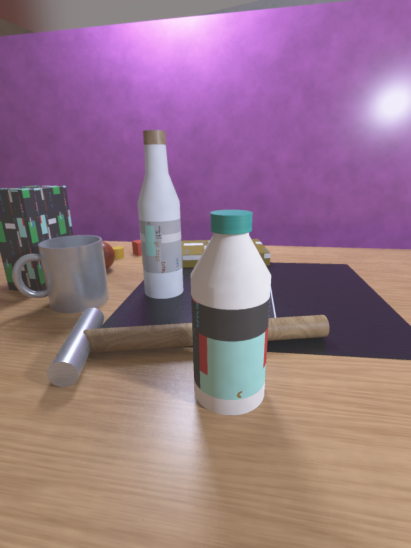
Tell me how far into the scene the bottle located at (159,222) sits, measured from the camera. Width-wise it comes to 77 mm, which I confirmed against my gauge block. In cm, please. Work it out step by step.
True size ~ 7.7 cm (from the question)
Endpoints: (138, 215), (179, 213)
Size in the image = sqrt((179 - 138)**2 + (215 - 213)**2) = 41 px
Focal length ~ 310 px
Depth = focal length * true size / size in the image = 310 * 7.7 / 41 = 58.2 cm
